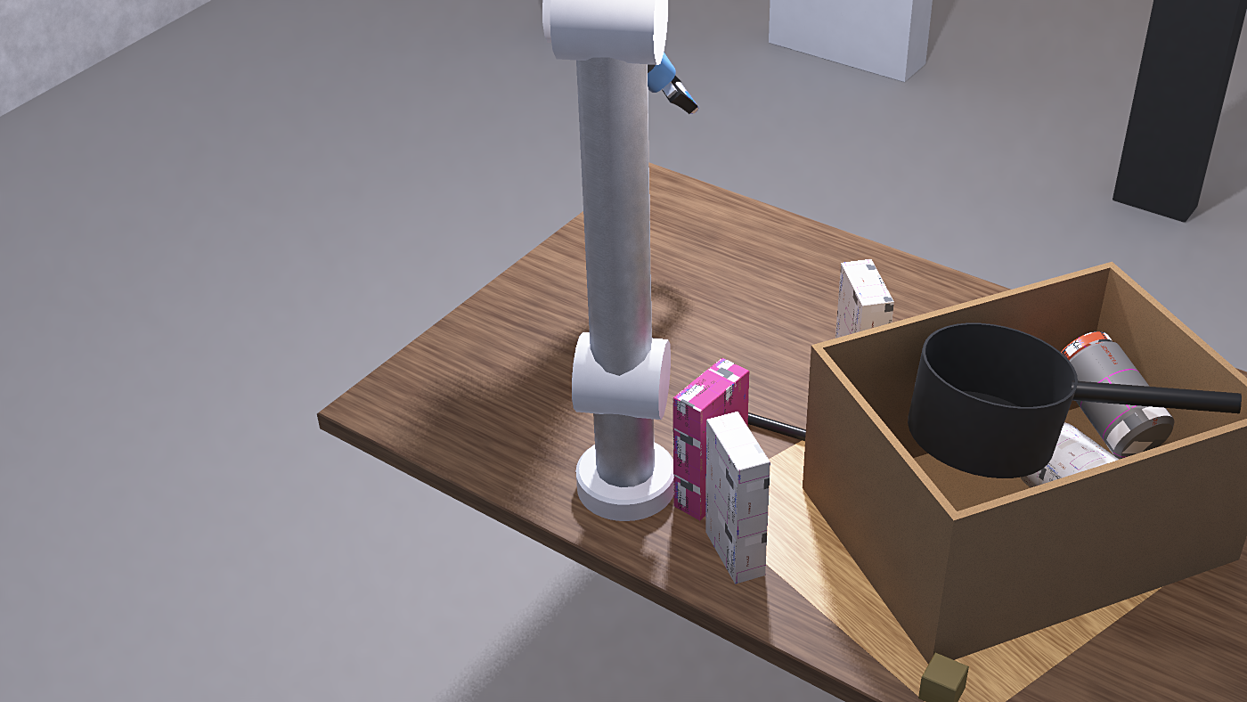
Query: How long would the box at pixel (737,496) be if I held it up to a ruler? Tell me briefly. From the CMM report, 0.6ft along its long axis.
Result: Based on your figure, 0.6ft.
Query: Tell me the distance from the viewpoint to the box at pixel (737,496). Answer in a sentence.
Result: The camera is 4.9ft from the box at pixel (737,496).
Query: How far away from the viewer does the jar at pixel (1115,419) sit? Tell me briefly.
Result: 5ft.
